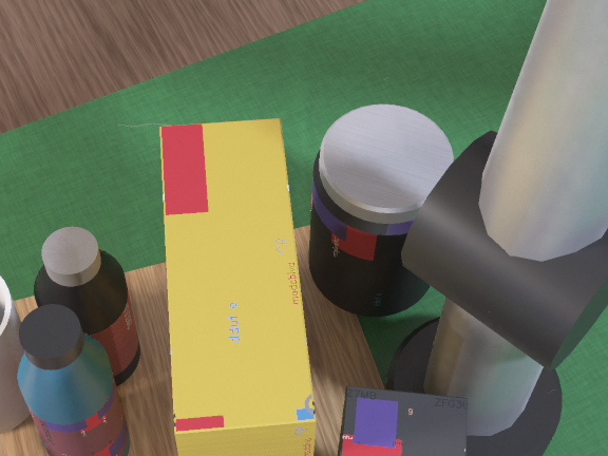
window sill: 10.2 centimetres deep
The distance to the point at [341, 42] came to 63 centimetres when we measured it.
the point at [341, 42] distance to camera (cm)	63
